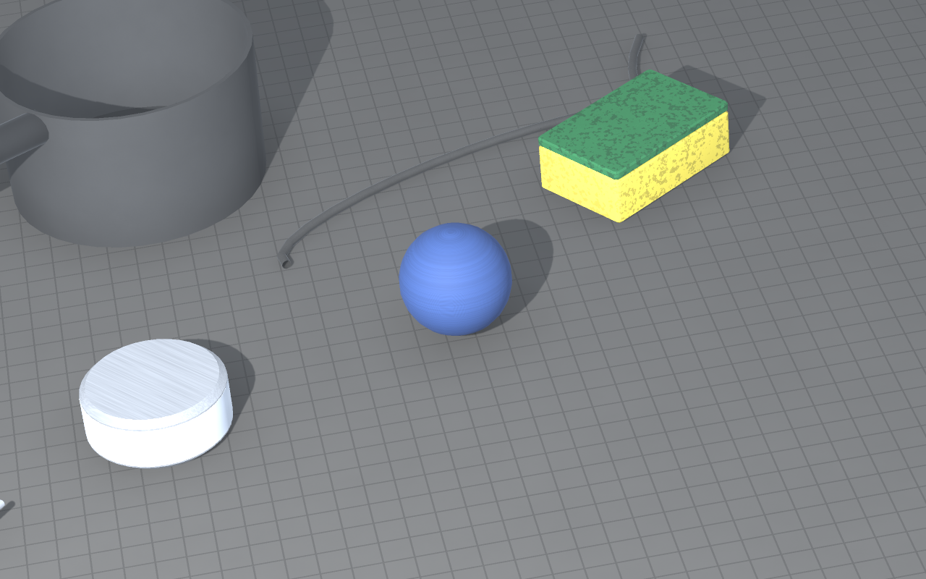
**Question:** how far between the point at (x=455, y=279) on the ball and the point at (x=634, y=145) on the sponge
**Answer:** Roughly 0.19 m.

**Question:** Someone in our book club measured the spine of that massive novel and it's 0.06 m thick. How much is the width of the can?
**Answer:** 0.08 m

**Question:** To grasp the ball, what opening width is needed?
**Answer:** 0.07 m

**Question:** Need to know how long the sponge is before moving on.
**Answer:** Around 0.12 m long.

